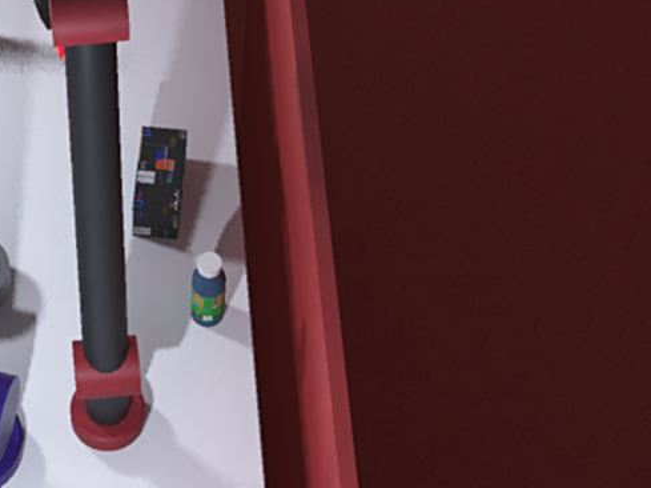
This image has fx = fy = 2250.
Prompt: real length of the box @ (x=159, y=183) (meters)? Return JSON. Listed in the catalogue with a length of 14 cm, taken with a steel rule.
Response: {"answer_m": 0.14}

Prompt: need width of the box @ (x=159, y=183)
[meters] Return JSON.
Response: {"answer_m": 0.06}

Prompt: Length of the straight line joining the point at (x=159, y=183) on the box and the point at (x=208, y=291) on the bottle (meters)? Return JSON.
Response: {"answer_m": 0.18}

